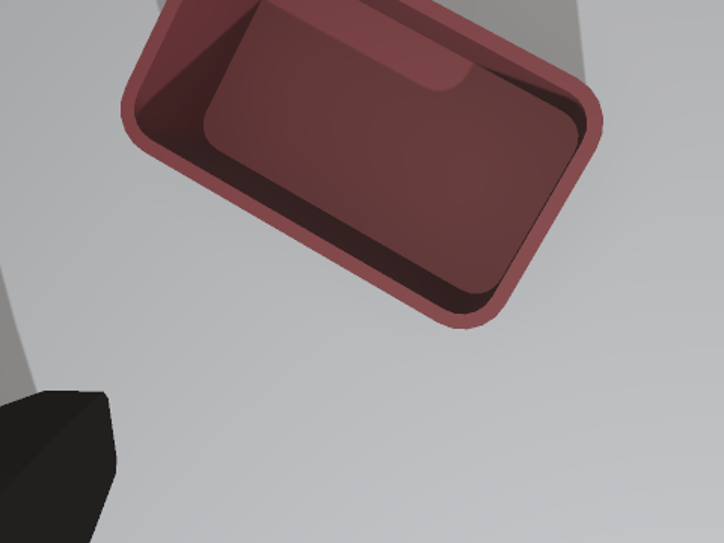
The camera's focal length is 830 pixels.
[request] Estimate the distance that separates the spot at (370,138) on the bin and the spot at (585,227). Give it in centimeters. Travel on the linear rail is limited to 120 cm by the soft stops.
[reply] 10.8
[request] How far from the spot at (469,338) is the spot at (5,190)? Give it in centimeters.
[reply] 25
